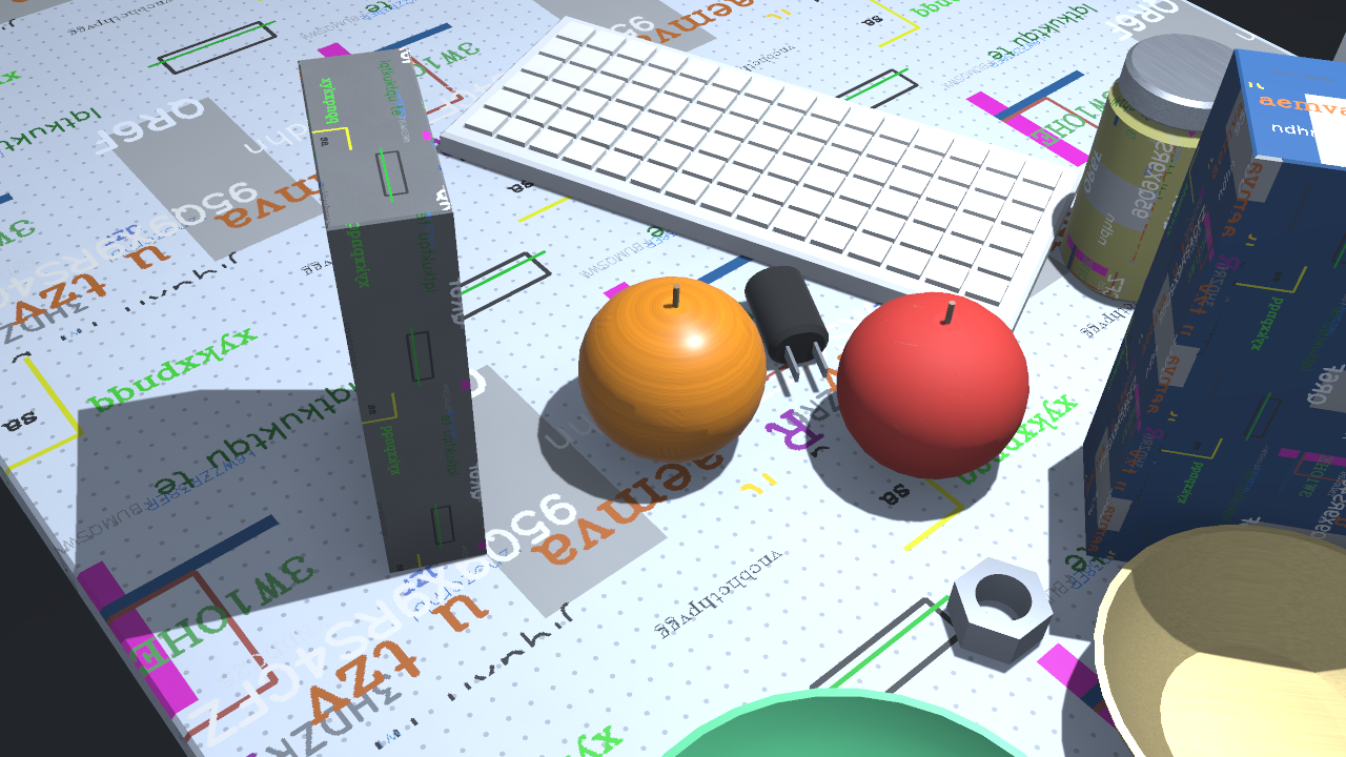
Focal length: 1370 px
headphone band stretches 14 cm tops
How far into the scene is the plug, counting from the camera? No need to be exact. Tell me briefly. 60 cm from the camera.
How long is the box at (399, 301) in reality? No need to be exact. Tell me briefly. Roughly 19 cm.
